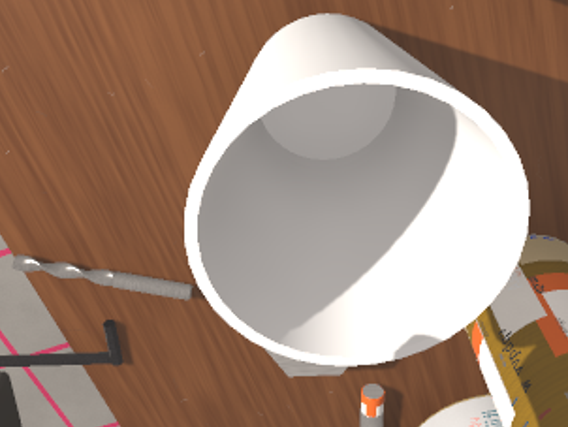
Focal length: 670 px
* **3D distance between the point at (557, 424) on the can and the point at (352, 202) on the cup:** 4 in.
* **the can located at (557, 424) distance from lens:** 8 in.
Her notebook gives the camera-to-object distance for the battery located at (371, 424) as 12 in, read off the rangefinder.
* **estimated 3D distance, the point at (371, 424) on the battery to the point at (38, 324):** 6 in.
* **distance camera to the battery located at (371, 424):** 12 in.
